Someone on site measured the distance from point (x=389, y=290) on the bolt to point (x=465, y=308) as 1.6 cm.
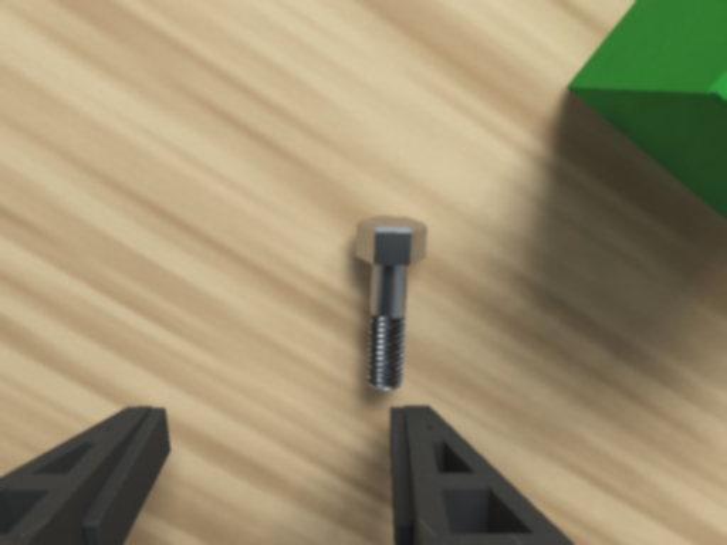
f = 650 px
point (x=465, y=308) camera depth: 10.9 cm
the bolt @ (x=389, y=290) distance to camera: 10 cm
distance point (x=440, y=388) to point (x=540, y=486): 2.7 cm
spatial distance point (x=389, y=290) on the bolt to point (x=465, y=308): 1.6 cm
